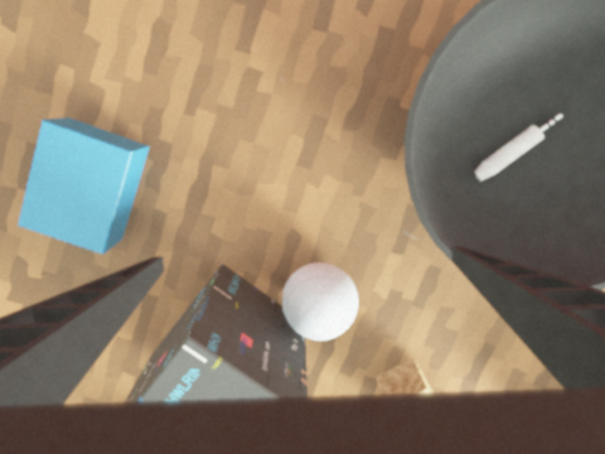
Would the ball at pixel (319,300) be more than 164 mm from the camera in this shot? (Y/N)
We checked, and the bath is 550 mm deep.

Y

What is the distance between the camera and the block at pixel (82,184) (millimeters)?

around 214 mm

